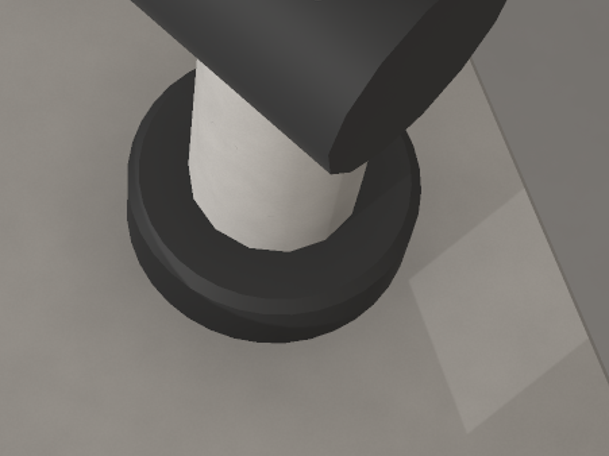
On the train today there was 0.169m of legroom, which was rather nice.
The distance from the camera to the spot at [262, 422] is 0.602m.
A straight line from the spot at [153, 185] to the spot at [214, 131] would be 0.065m long.
